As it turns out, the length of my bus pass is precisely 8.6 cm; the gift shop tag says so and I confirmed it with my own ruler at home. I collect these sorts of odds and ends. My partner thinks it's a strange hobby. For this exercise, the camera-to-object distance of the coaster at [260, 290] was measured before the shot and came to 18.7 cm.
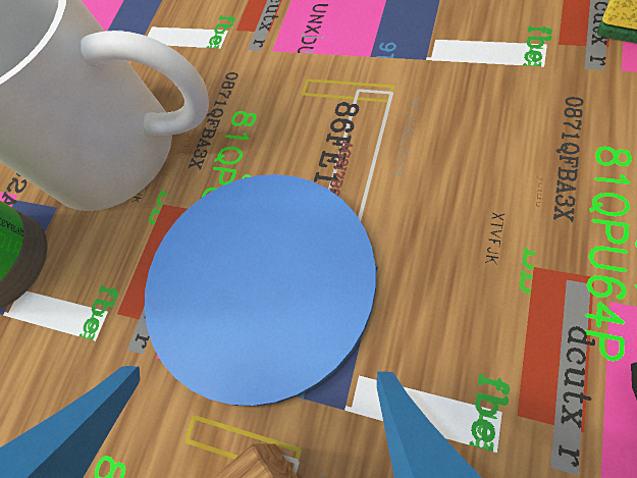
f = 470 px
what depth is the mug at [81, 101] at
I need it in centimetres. 17.6 cm.
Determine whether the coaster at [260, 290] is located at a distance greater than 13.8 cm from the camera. Yes.
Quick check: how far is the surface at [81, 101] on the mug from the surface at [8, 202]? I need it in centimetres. 9.7 cm.
